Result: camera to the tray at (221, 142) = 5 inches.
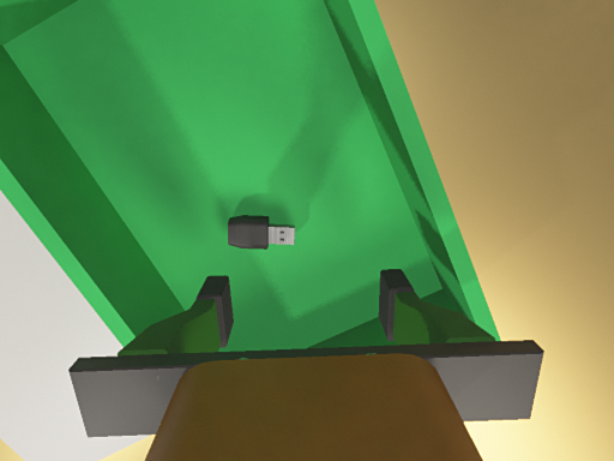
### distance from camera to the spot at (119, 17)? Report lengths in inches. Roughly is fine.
4

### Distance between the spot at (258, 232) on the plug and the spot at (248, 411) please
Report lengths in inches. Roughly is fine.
3

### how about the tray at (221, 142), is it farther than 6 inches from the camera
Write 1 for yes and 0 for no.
0

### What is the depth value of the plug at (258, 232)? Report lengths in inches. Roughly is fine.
5

